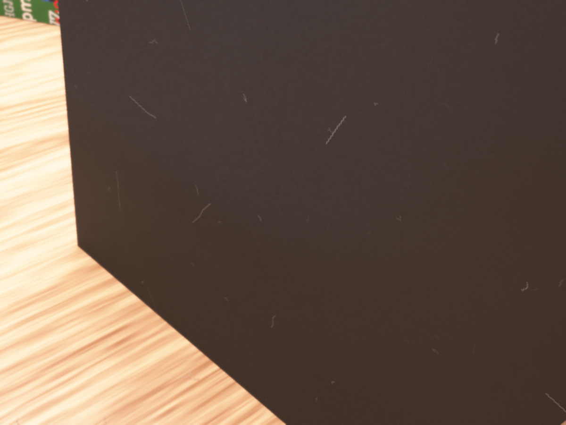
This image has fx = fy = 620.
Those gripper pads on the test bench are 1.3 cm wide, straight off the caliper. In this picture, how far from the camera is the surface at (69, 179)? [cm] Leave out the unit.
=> 33.1
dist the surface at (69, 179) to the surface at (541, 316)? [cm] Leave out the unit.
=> 25.7
